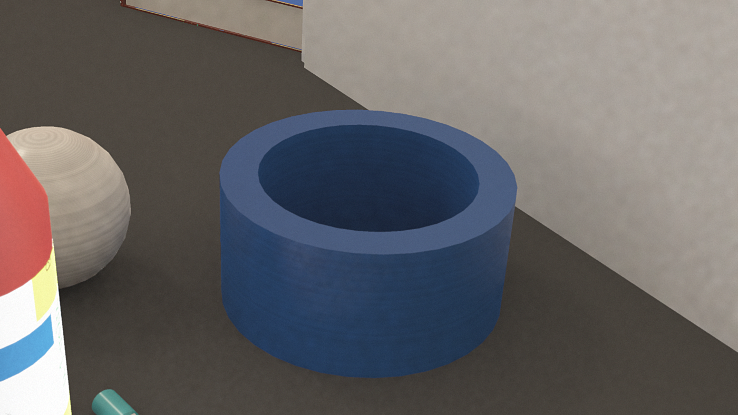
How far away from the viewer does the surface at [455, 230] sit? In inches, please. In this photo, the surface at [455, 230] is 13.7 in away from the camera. 13.7
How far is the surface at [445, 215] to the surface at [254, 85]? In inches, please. 6.9
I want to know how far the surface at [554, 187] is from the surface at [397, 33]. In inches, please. 4.4
